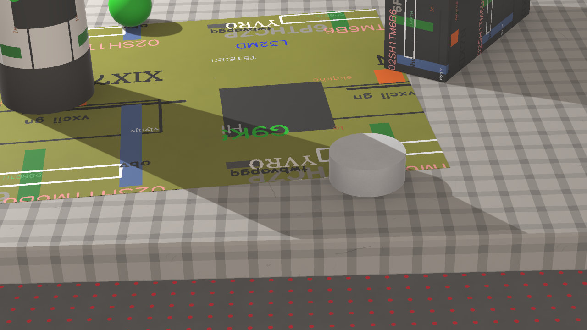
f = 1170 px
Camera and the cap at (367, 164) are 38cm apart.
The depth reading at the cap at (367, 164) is 38cm.
